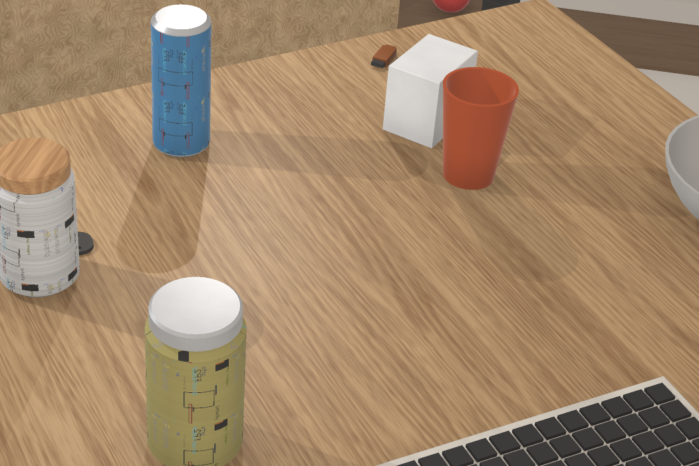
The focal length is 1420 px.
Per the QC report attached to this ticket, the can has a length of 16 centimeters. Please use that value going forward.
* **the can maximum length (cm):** 16
